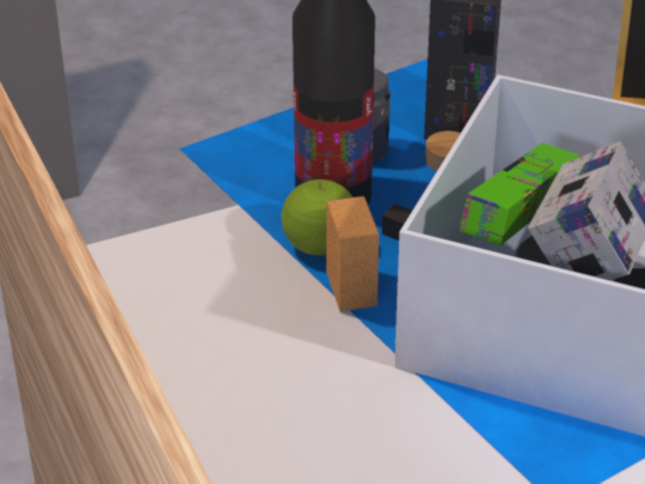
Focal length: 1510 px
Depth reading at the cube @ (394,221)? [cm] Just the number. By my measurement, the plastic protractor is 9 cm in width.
166
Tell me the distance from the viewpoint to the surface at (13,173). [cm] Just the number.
136
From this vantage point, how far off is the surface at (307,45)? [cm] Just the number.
158
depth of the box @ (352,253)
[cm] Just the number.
153
